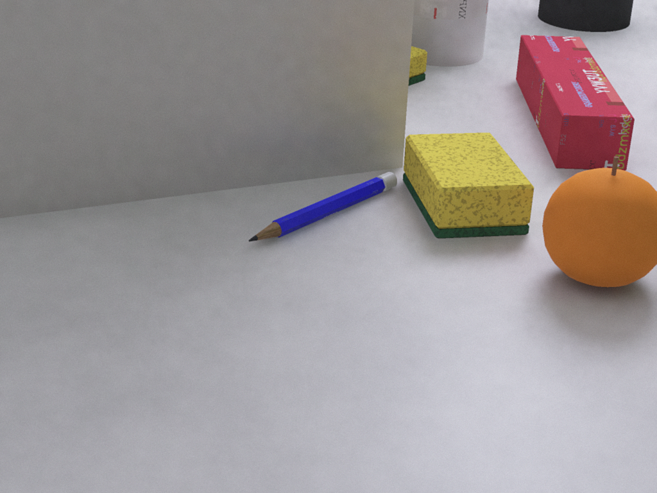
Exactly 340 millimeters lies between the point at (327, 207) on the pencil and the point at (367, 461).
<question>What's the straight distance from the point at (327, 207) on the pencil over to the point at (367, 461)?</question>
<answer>340 millimeters.</answer>
